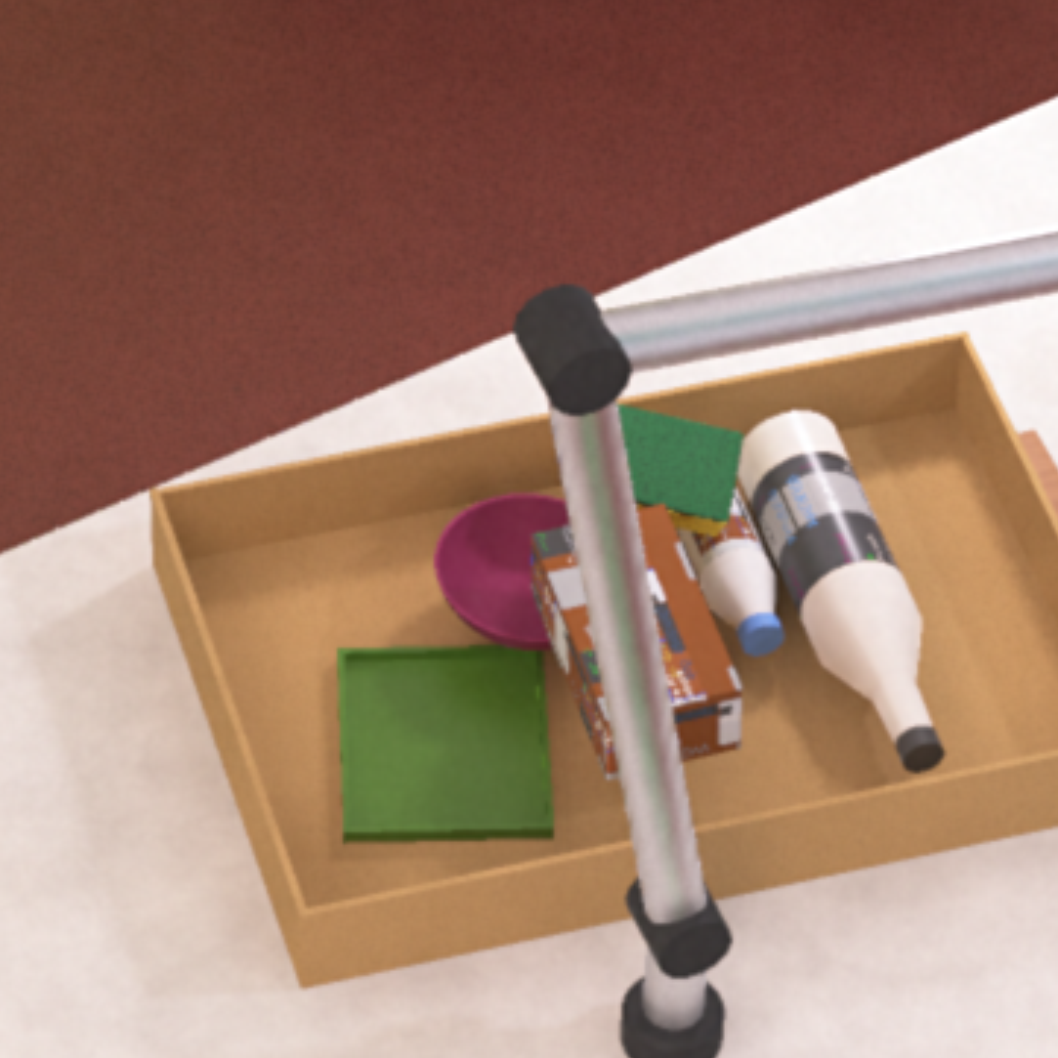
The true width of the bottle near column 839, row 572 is 0.07 m.
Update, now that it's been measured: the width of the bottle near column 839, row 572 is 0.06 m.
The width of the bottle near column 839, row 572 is 0.06 m.
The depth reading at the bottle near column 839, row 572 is 3.43 m.
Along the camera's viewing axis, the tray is 3.42 m out.
